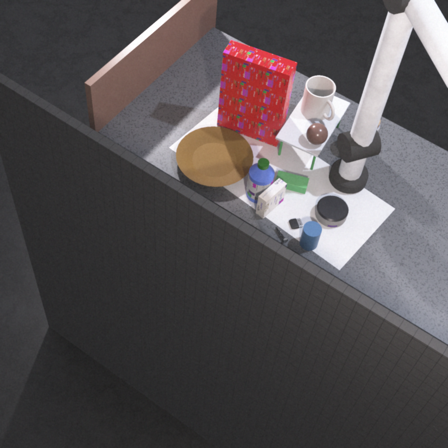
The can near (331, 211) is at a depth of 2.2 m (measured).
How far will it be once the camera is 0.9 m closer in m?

That would be 1.3 m.

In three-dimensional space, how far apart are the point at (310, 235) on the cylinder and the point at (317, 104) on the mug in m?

As the crow flies, the point at (310, 235) on the cylinder to the point at (317, 104) on the mug is 0.4 m.

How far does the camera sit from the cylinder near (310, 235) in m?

The distance from the camera to the cylinder near (310, 235) is 2.1 m.

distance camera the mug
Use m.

The camera is separated from the mug by 2.3 m.

